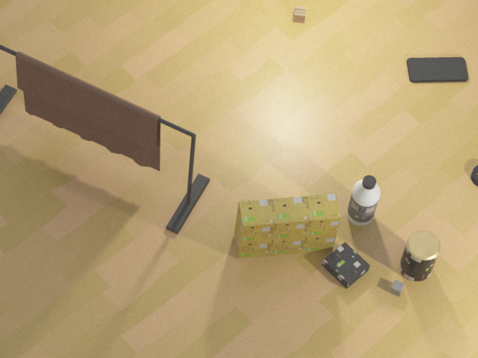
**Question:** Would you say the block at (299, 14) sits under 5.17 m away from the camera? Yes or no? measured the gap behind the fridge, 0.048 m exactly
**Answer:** Yes

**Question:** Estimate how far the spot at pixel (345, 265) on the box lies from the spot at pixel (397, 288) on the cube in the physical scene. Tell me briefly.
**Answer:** Approximately 0.12 m.

